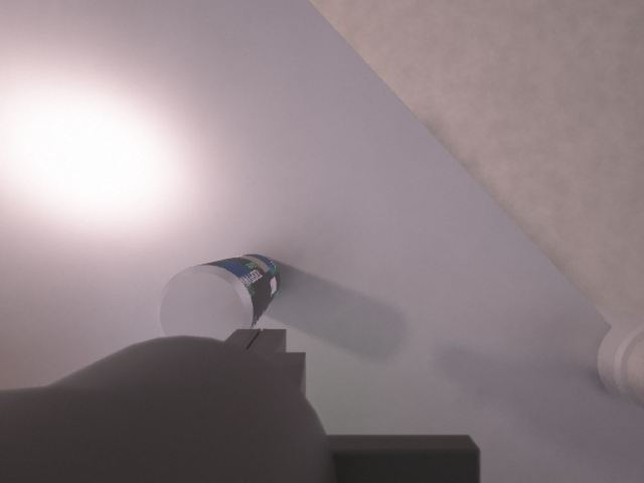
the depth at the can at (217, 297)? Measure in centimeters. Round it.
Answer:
16cm.
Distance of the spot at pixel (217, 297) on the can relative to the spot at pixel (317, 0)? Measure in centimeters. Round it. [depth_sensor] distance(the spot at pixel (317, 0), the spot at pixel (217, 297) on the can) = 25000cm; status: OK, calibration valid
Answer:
That 25000cm doesn't fit this picture. I'd estimate 119cm.
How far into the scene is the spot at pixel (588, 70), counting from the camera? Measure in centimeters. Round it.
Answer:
103cm.
